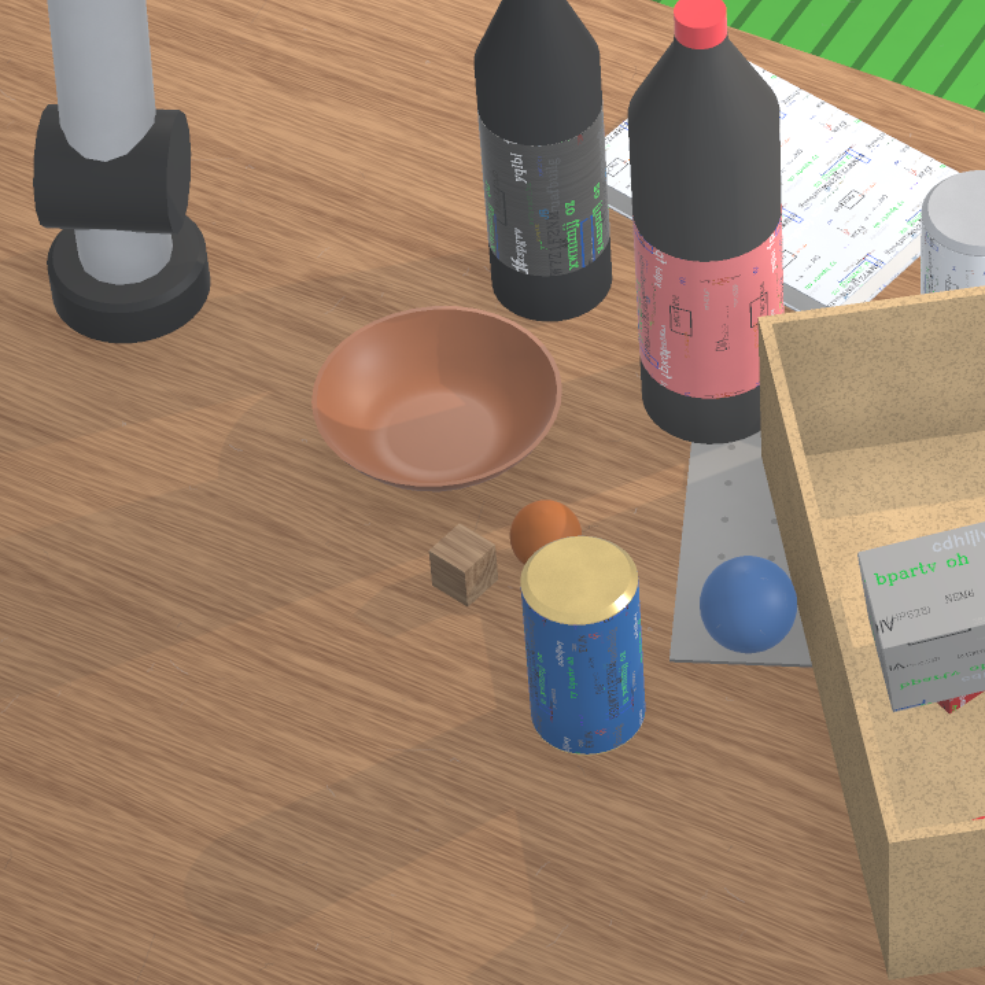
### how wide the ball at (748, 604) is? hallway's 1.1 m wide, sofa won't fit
About 0.06 m

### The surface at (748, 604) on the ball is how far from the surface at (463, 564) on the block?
About 0.18 m

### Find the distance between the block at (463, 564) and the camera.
About 2.84 m

